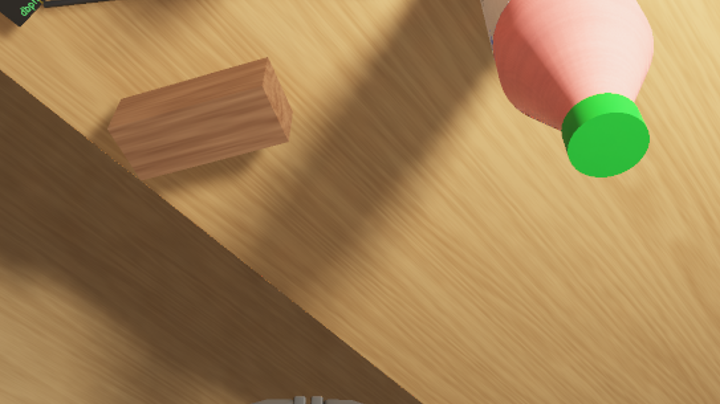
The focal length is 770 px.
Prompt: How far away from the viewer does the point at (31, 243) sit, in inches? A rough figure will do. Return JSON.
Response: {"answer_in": 33}

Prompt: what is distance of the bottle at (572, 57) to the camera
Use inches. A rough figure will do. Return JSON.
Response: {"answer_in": 12}

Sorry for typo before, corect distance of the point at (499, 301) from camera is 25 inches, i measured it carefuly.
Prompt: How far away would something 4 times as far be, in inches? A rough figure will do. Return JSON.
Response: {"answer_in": 100}

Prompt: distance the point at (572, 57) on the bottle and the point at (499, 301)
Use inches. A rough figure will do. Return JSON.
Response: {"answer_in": 14}

